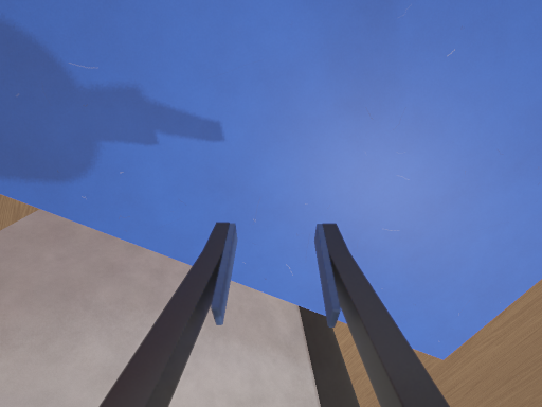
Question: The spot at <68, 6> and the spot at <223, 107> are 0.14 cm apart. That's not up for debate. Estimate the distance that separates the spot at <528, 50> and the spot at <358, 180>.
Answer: I get 12.9 cm.

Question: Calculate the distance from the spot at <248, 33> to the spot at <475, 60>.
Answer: ~14.4 cm

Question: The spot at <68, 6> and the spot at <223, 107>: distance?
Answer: It looks closer to 9.3 cm, so I'd double-check that 0.14 cm.

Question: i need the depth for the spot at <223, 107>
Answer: Approximately 15.5 cm.

